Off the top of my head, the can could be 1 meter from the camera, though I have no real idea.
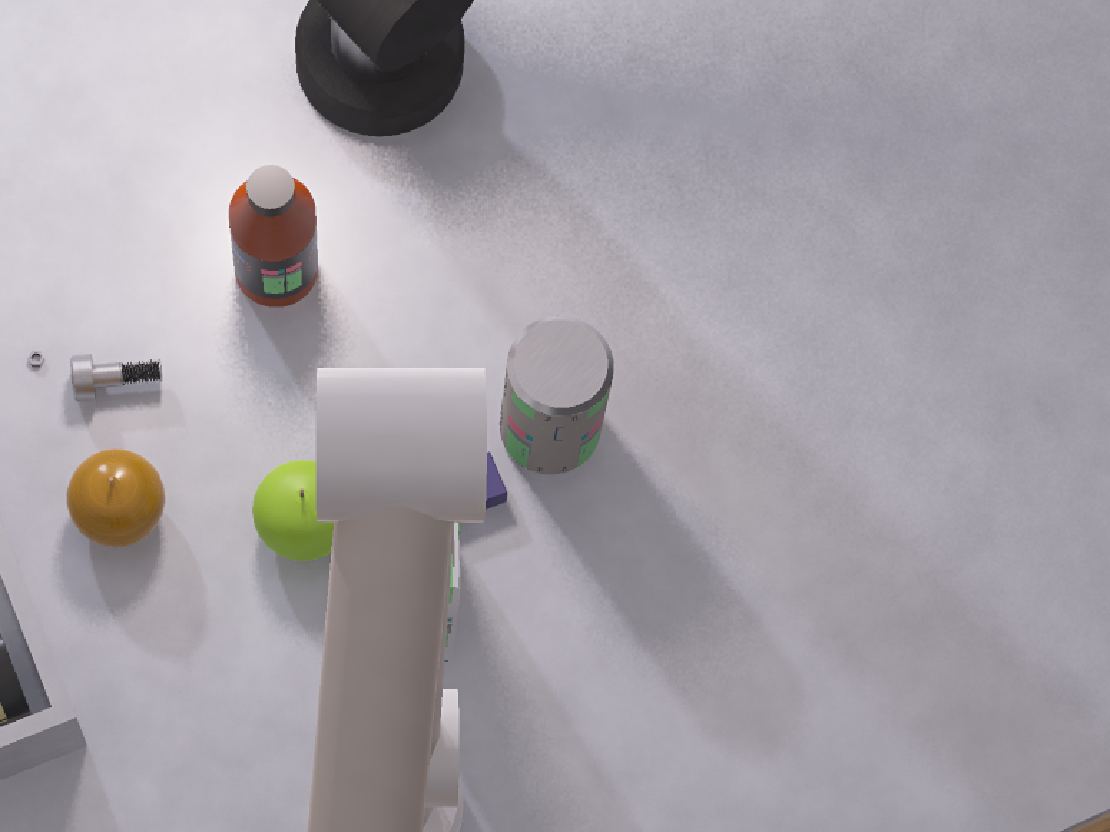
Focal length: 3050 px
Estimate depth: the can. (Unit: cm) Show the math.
Physical size ≈ 6.2 cm
Endpoints: (505, 389), (606, 401)
Apparent size = √((606 − 505)² + (401 − 389)²) = 102 px
Depth = focal length × physical size / apparent size = 3050 × 6.2 / 102 = 185.4 cm
